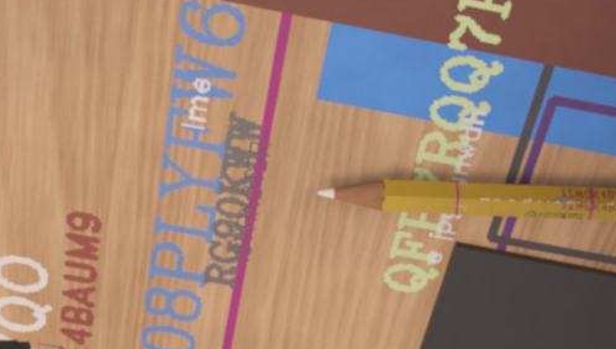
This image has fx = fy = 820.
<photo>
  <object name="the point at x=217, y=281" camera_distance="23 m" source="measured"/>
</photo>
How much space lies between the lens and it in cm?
I think there's been a mix-up: it looks like 23 cm, not 23 m.
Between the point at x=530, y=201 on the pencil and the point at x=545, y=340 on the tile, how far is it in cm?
5 cm
